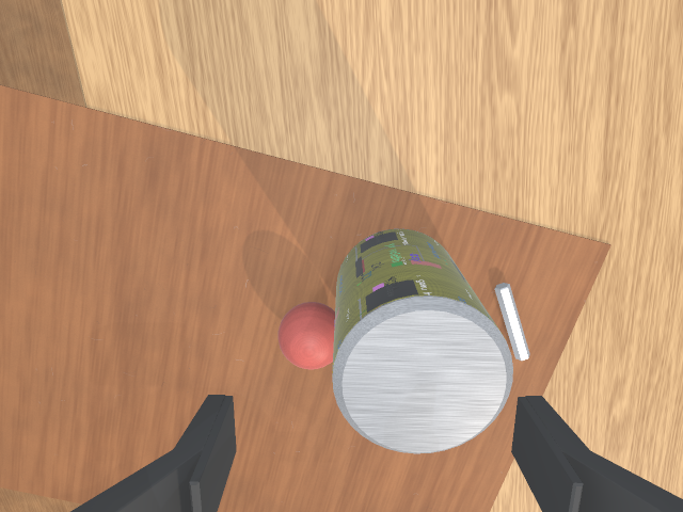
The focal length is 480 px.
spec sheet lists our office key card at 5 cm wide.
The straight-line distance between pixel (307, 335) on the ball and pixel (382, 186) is 10 cm.
